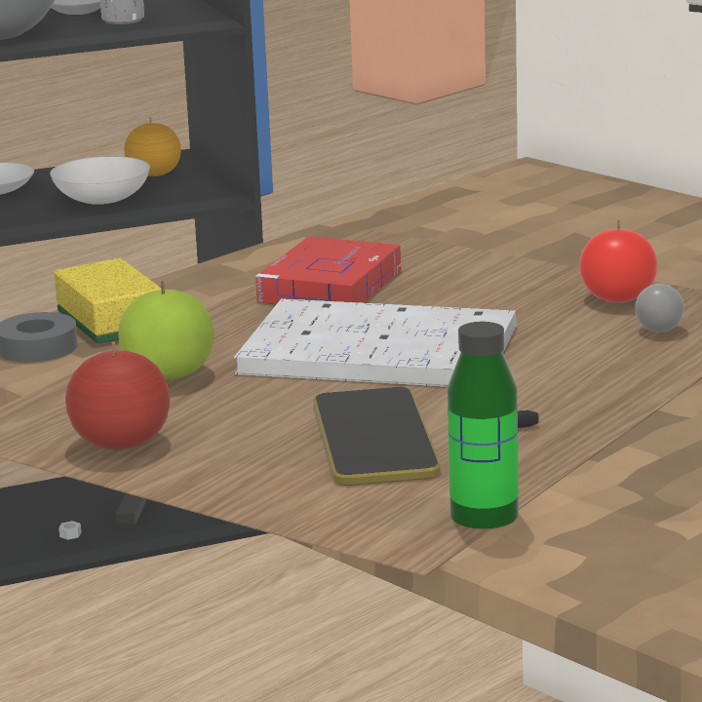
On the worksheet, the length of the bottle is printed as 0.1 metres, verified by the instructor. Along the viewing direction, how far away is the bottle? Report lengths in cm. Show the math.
Physical size ≈ 10.0 cm (given)
Opposite edges: (481, 322), (484, 527)
Apparent size = √((484 - 481)² + (527 - 322)²) = 205 px
Focal length ≈ 2190 px
Depth = focal length · physical size / apparent size = 2190 · 10.0 / 205 = 106.8 cm
